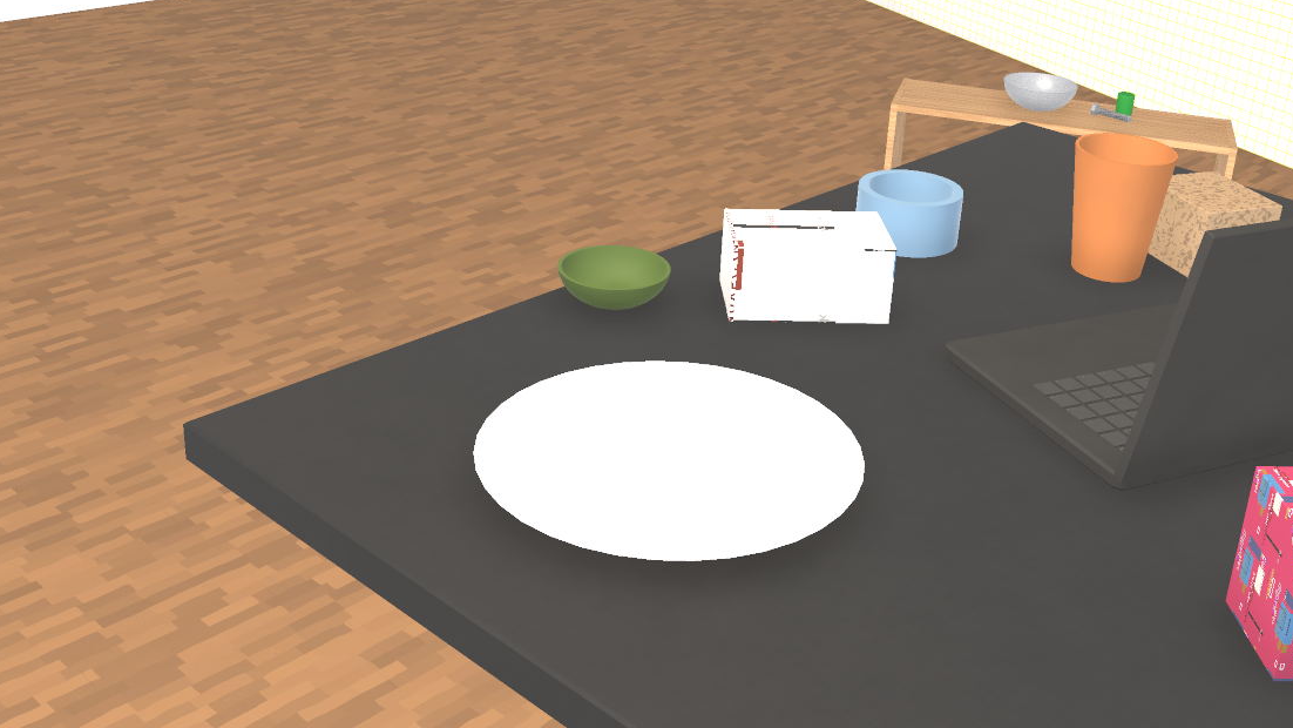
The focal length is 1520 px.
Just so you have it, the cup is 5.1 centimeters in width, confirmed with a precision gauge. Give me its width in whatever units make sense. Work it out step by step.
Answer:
True span ≈ 5.1 cm, as given
There's nothing to calculate: the width is 5.1 cm.
